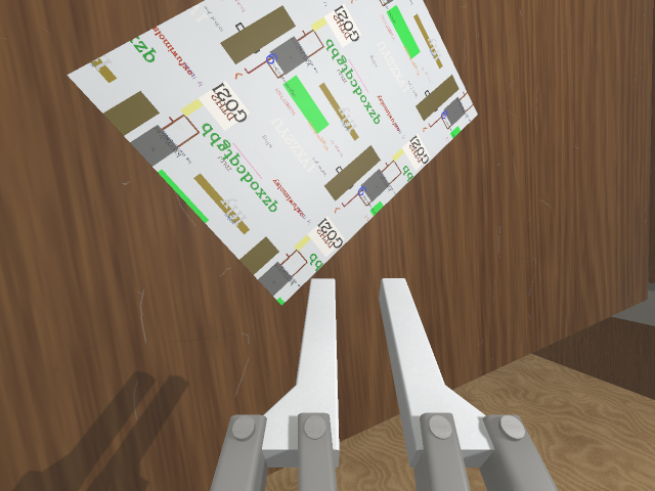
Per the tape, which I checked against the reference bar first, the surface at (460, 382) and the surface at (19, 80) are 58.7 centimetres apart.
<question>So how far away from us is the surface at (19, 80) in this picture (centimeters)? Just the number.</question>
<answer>22.7</answer>
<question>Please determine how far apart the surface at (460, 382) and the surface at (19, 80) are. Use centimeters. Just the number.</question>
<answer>58.7</answer>
